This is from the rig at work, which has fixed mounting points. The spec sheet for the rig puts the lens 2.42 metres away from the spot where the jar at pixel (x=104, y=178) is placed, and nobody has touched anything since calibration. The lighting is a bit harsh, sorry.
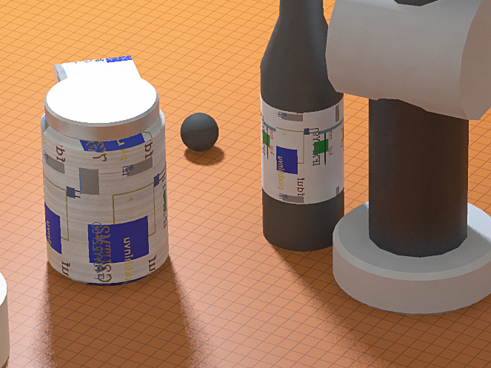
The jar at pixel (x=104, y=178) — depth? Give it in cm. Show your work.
Depth ≈ 242.0 cm (your figure)
Answer: 242.0 cm
